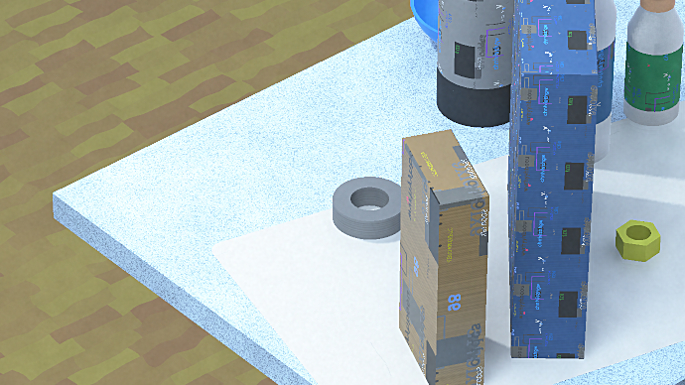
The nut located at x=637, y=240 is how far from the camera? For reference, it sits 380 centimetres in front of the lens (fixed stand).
380 centimetres
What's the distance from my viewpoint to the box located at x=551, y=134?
354 centimetres
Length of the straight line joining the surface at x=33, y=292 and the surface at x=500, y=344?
170 centimetres
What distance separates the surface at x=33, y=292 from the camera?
532 centimetres
